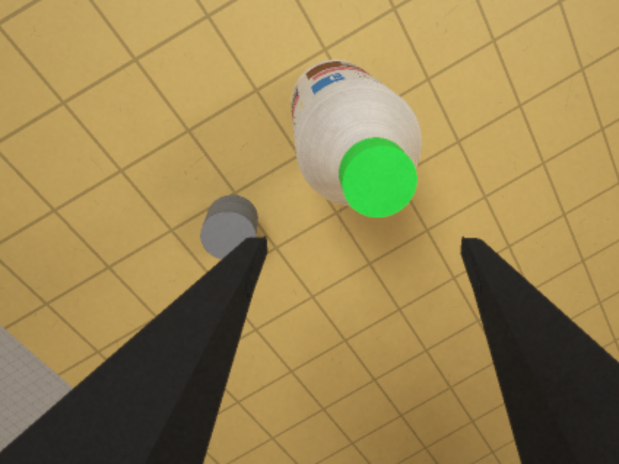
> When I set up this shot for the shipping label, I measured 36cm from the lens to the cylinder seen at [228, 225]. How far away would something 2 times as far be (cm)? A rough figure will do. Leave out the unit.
72
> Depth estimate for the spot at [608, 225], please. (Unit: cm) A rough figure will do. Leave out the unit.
42
